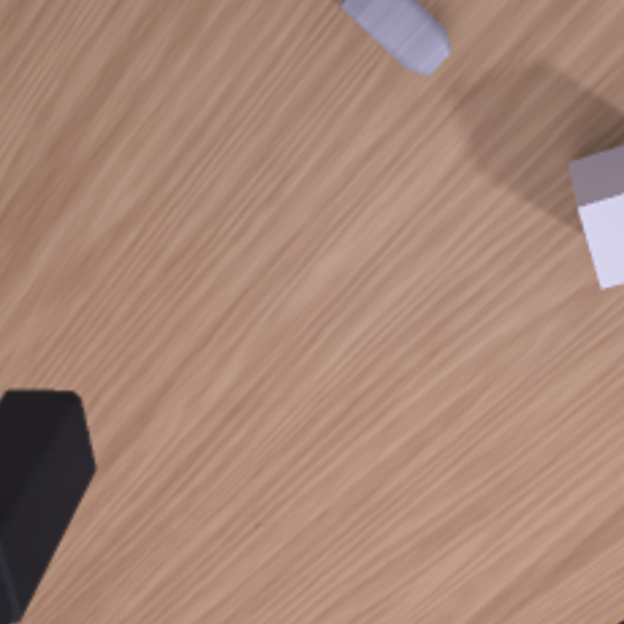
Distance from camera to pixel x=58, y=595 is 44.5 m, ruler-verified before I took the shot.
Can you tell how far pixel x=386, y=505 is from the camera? 39.5 cm
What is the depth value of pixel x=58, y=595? 44.5 m can't be right. It looks like about 44.5 cm.
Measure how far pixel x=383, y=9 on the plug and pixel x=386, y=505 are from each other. 19.6 cm
